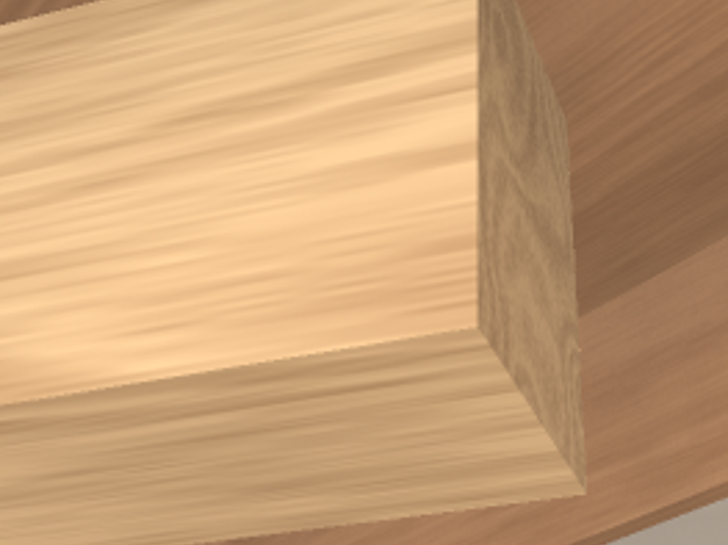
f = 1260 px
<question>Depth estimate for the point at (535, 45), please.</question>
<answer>Its depth is about 14.5 centimetres.</answer>
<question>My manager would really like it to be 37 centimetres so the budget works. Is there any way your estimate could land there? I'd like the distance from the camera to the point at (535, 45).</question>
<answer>Its depth is about 14.5 centimetres.</answer>
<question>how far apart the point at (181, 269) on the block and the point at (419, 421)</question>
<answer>Around 2.6 centimetres.</answer>
